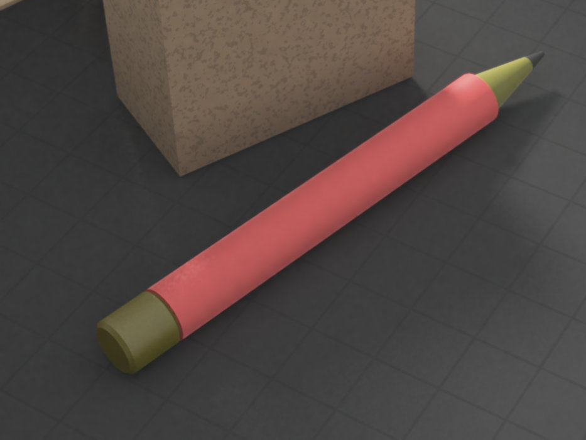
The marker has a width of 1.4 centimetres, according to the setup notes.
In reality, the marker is 1.4 centimetres wide.
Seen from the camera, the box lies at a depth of 39.5 centimetres.
